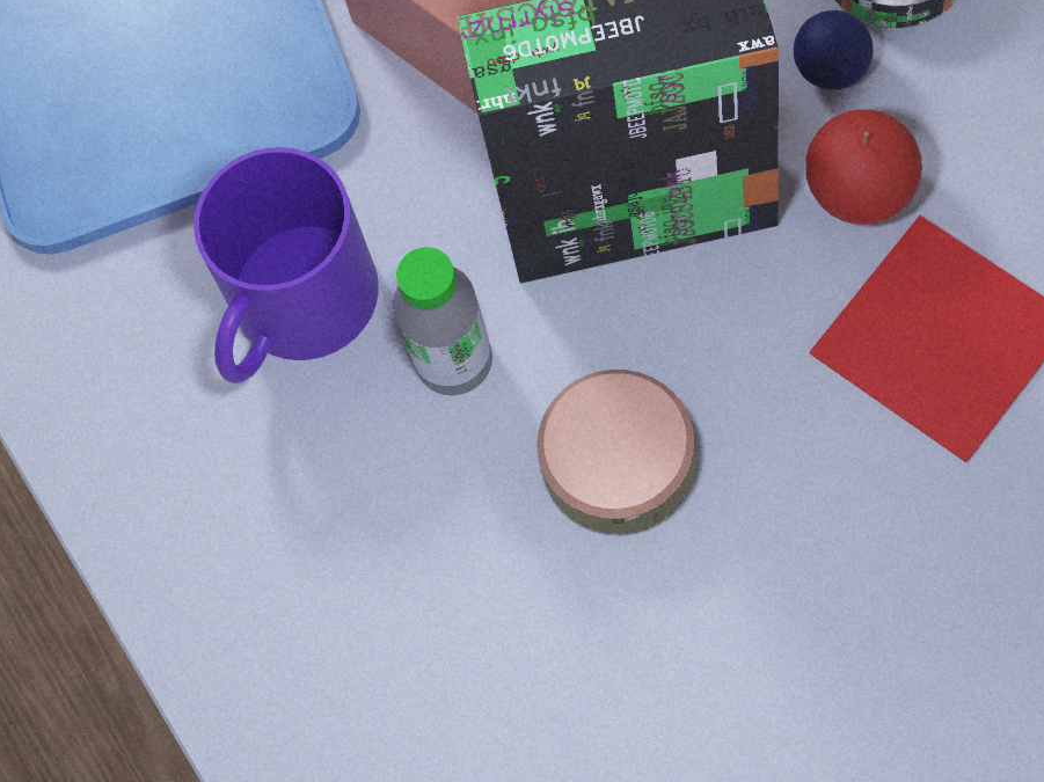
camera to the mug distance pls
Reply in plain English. In camera coordinates, the mug has a depth of 52.9 inches.
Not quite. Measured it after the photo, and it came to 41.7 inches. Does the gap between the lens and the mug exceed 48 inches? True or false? False
